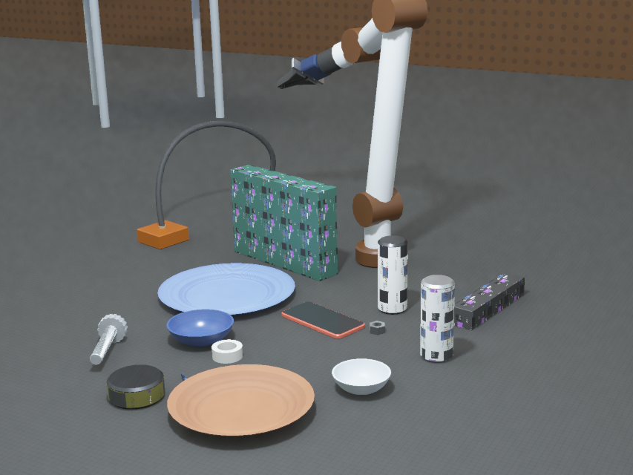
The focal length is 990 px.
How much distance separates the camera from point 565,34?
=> Approximately 3.89 m
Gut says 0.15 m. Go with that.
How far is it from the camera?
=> Approximately 3.89 m
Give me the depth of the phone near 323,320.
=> Approximately 1.74 m
